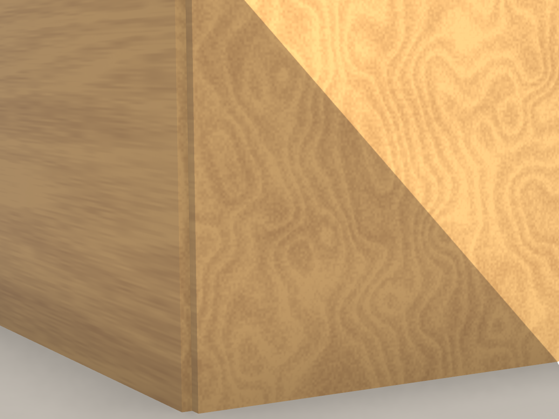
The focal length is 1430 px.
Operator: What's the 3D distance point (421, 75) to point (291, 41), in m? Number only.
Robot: 0.05
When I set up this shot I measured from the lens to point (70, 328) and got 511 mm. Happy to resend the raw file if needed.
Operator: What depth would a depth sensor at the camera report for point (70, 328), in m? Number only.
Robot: 0.511
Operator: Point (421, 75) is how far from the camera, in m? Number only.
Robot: 0.462
